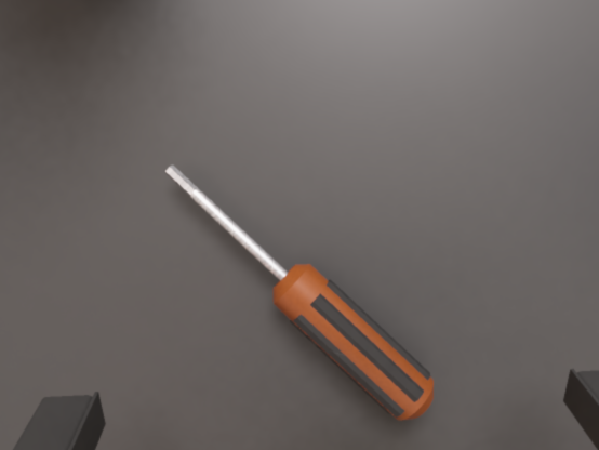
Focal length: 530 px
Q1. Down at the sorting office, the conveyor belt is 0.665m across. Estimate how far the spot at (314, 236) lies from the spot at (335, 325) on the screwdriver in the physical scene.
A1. approx. 0.028m

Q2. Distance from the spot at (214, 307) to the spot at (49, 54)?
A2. approx. 0.091m

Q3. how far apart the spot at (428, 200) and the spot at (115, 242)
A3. approx. 0.095m

